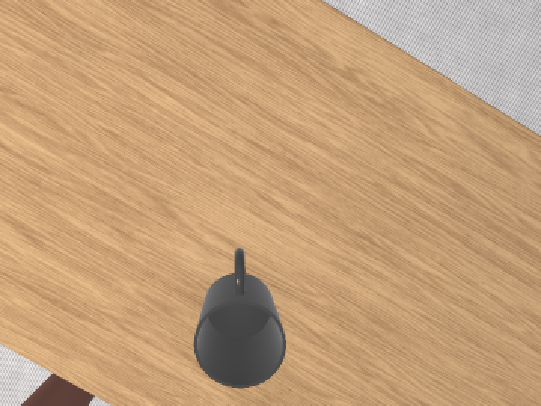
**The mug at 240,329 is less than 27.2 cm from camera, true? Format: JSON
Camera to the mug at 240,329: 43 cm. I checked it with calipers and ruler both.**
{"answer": false}

